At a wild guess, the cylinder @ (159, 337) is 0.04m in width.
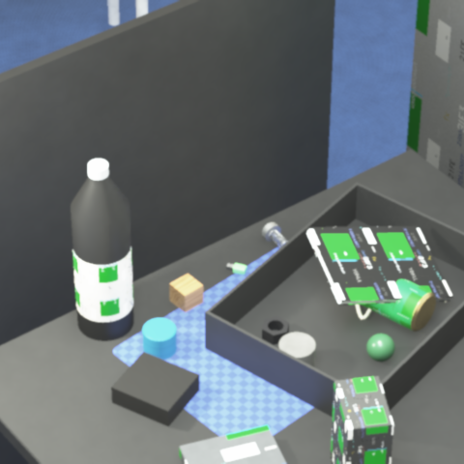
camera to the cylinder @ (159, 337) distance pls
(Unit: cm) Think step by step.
Actual size ≈ 5.0 cm
Edges: (143, 338), (176, 338)
Apparent size = 176 - 143 = 33 px
Focal length ≈ 1990 px
Distance from the camera = focal length * actual size / apparent size = 1990 * 5.0 / 33 = 301.5 cm
